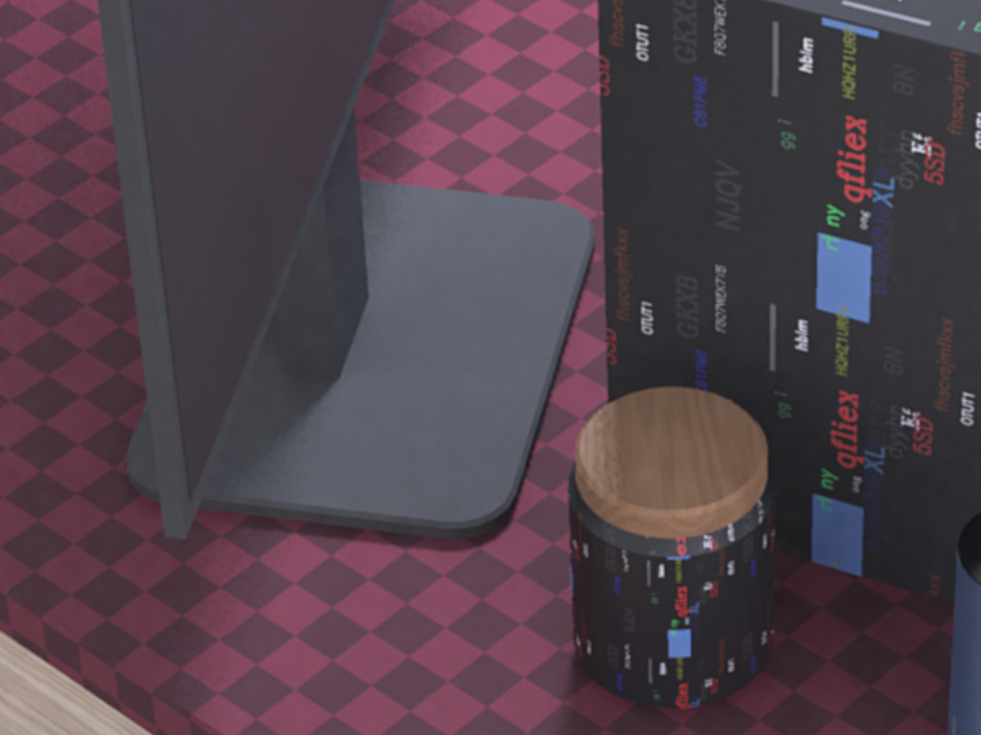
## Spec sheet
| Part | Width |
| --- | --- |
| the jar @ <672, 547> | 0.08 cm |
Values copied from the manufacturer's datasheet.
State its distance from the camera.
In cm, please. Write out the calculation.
0.08 cm can't be right, so I'll go by the picture.
Actual size ≈ 7.9 cm
Edge pixels: (570, 547), (773, 547)
Apparent size = 773 - 570 = 203 px
Focal length ≈ 4180 px
Depth = focal length × actual size / apparent size = 4180 × 7.9 / 203 = 162.7 cm
